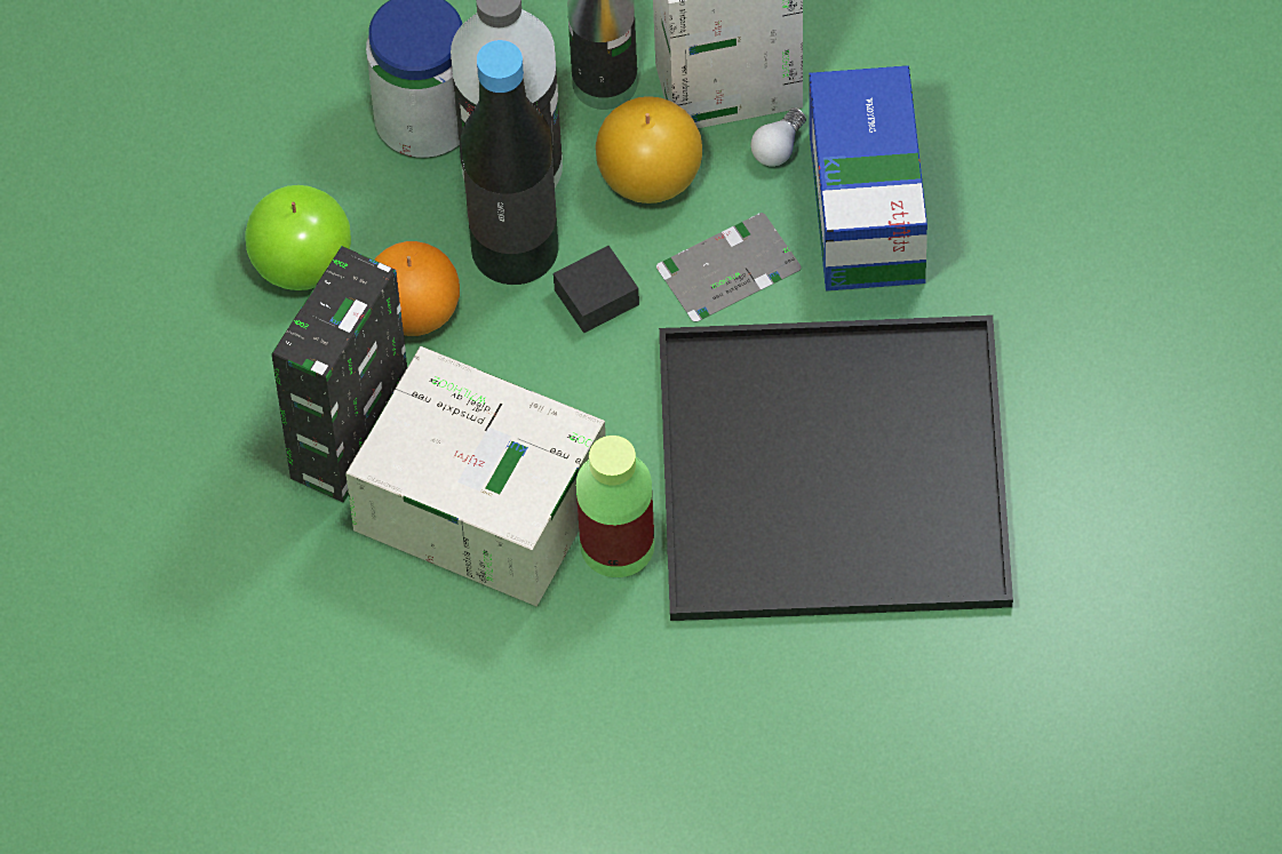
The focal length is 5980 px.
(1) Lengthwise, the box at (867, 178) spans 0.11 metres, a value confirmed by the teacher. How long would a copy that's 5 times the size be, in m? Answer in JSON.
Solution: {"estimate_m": 0.55}
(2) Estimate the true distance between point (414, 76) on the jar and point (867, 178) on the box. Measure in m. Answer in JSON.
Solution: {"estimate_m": 0.23}
